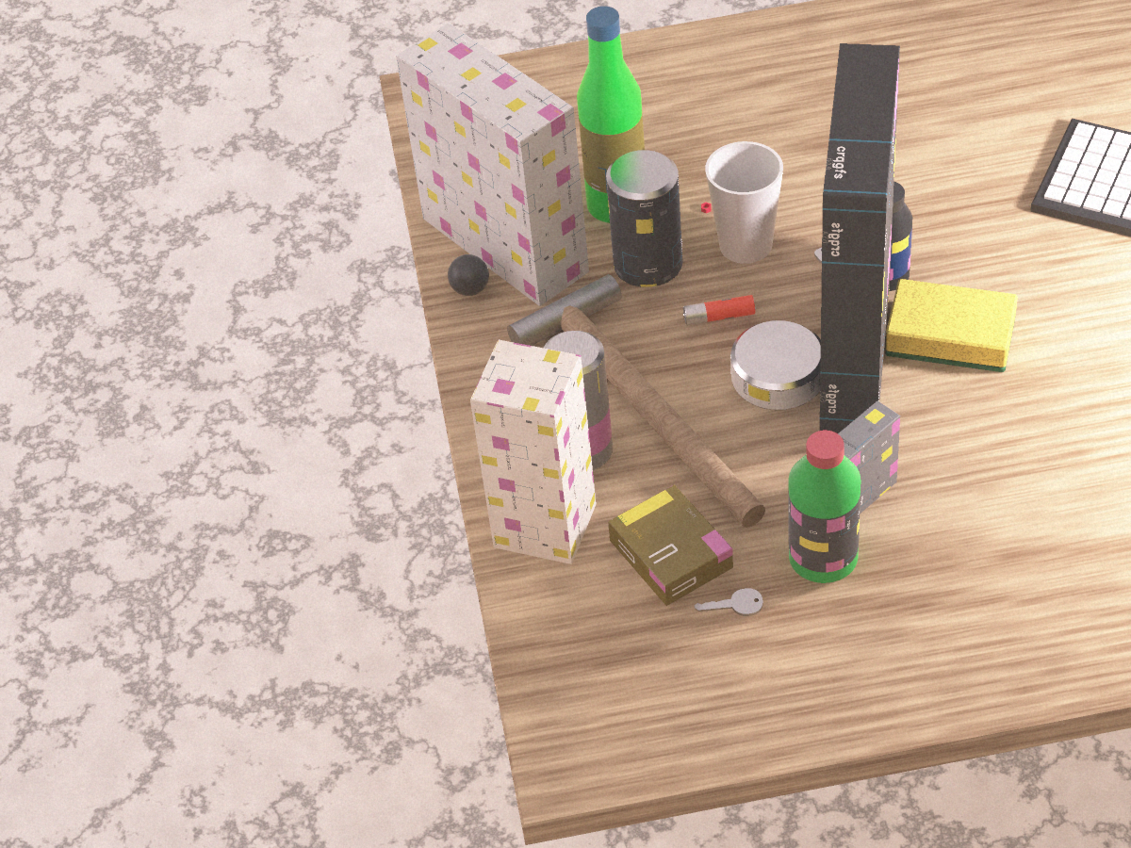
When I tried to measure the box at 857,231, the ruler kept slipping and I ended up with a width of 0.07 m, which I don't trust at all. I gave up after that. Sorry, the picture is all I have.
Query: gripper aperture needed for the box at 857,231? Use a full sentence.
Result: The physical width of the box at 857,231 comes out to 0.05 m.
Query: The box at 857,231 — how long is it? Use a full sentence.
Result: Along its longest axis, the box at 857,231 measures 0.33 m.
